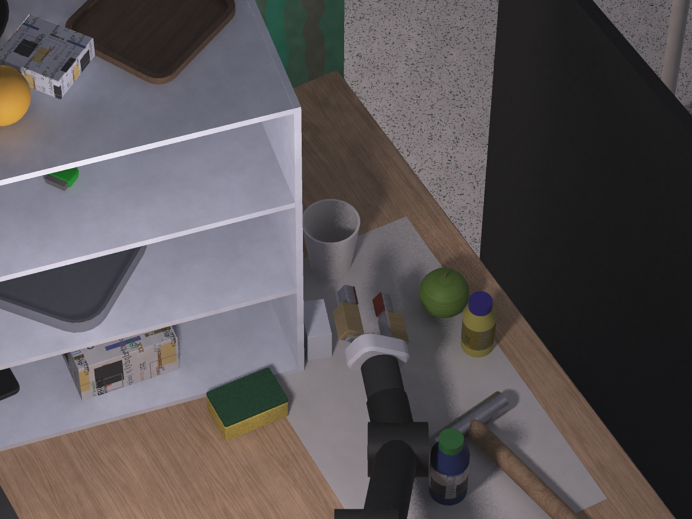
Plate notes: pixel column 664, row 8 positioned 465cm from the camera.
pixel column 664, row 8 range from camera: 465cm
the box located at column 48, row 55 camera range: 286cm
